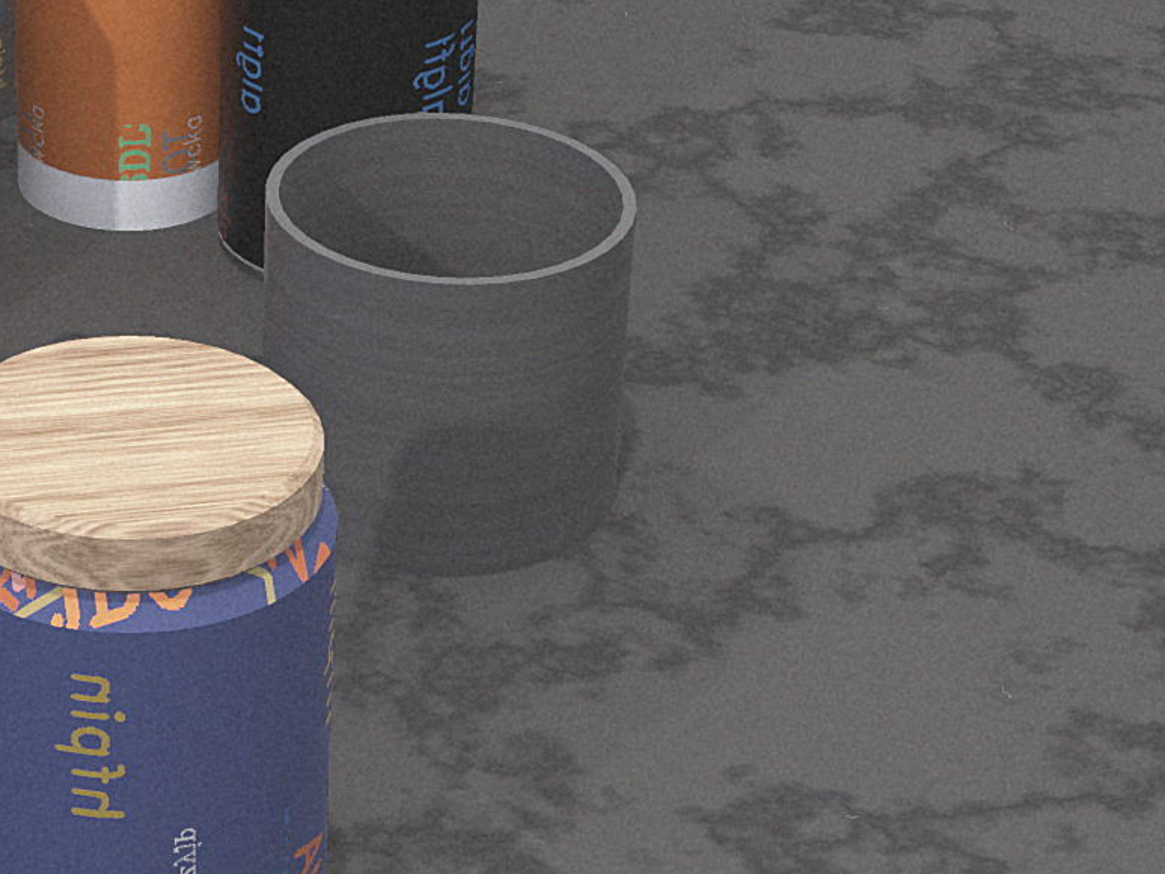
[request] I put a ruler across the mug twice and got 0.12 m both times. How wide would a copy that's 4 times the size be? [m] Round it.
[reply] 0.48
